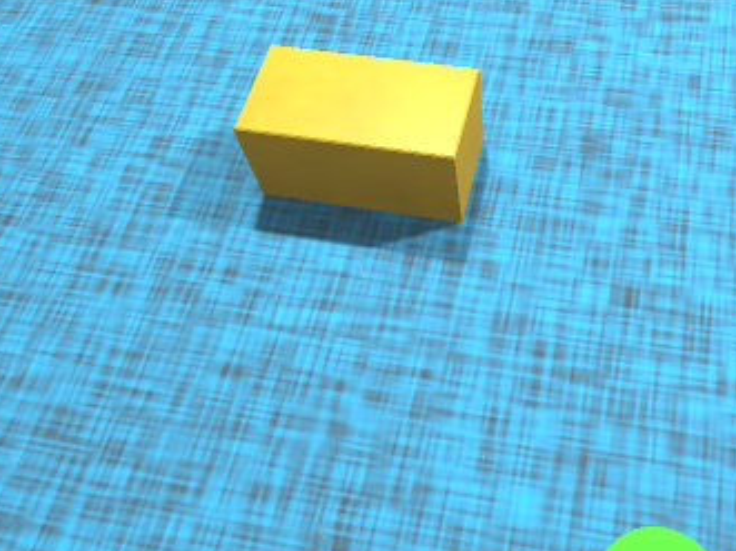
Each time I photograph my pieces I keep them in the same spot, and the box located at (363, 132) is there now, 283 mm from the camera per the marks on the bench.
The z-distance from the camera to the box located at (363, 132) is 283 mm.
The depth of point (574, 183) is 304 mm.
